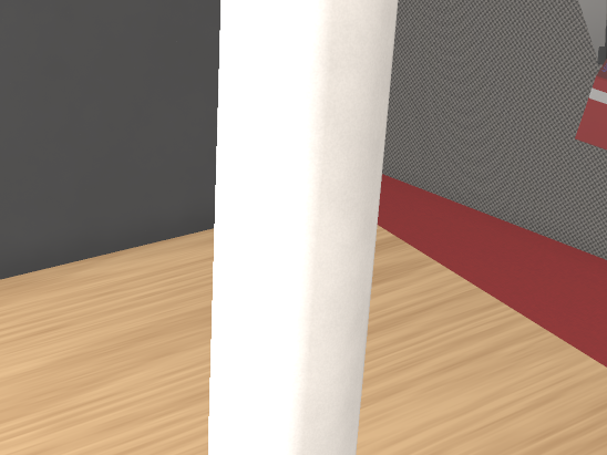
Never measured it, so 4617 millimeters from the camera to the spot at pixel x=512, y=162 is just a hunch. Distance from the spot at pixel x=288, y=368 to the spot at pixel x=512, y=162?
They're about 2783 millimeters apart.
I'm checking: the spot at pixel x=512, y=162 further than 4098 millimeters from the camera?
No
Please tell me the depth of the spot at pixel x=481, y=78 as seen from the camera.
Approximately 2989 millimeters.
